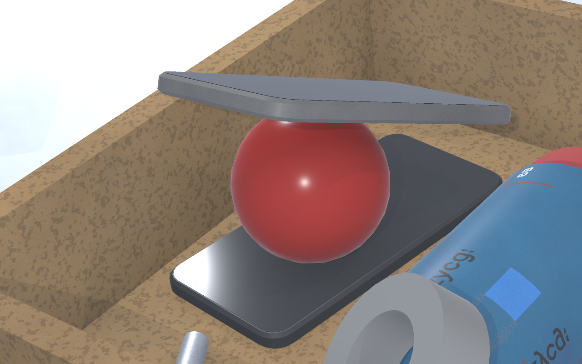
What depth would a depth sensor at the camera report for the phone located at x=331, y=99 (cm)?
Around 51.2 cm.
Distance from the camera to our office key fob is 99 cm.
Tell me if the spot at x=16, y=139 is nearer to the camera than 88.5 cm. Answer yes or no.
Yes.
